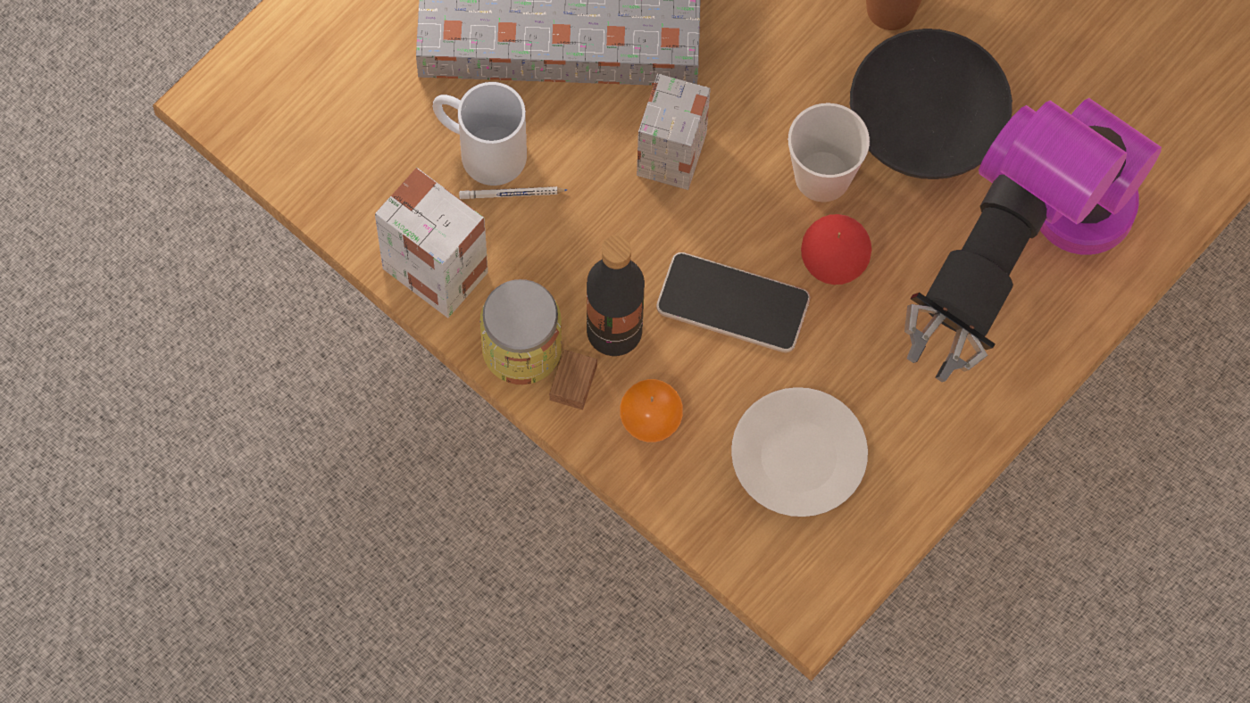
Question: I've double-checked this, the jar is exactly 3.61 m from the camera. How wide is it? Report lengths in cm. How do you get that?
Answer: Distance ~ 361.0 cm (from the question)
Edge pixels: (480, 331), (561, 331)
Span in the image = 561 - 480 = 81 px
Focal length ~ 3470 px
True span = distance * span in the image / focal length = 361.0 * 81 / 3470 = 8.4 cm
